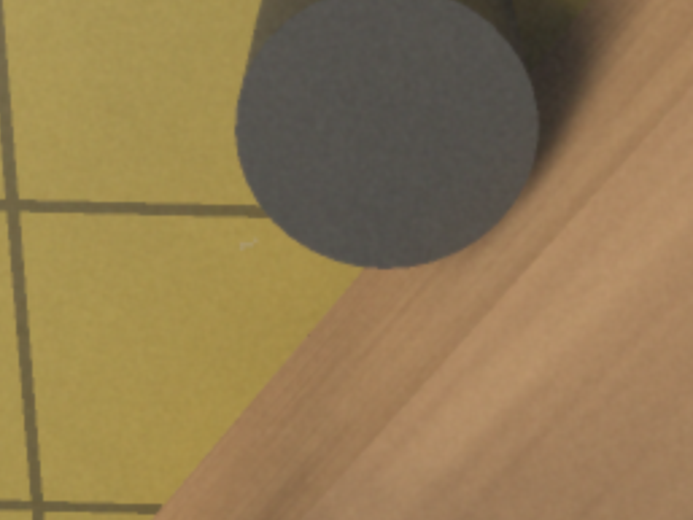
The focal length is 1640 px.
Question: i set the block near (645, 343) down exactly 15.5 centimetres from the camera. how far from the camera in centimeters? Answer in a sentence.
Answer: The depth is 15.5 centimetres.

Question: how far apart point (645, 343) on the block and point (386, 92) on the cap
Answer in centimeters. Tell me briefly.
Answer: Straight line: 3.4 centimetres.

